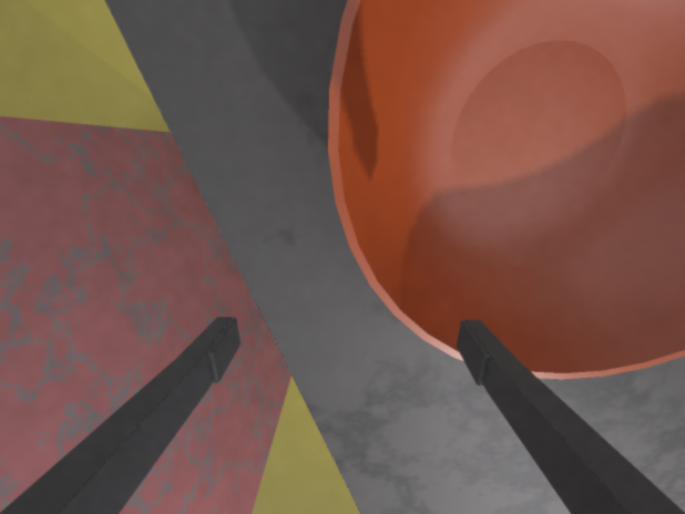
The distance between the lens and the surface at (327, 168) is 5 inches.
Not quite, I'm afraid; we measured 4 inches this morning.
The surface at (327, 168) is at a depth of 4 inches.
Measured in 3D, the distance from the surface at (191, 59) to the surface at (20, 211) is 12 inches.
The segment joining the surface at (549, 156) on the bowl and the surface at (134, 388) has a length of 17 inches.
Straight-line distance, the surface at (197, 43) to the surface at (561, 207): 5 inches.
